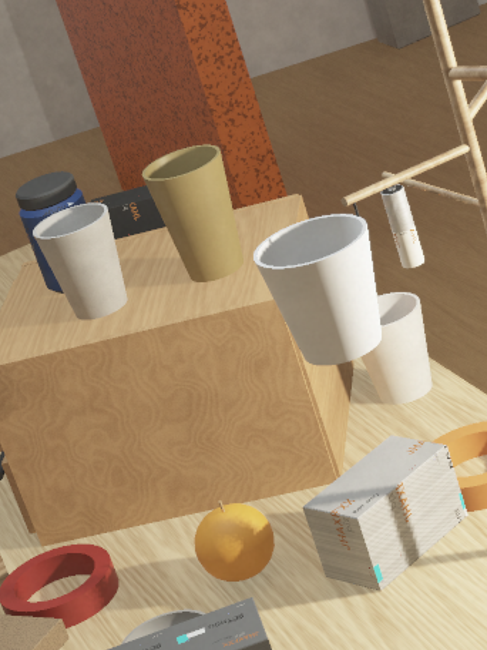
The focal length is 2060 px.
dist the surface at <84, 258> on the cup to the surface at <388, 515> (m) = 0.38
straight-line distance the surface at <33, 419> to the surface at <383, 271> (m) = 2.02
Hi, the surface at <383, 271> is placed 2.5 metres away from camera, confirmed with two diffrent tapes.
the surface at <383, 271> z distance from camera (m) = 2.5
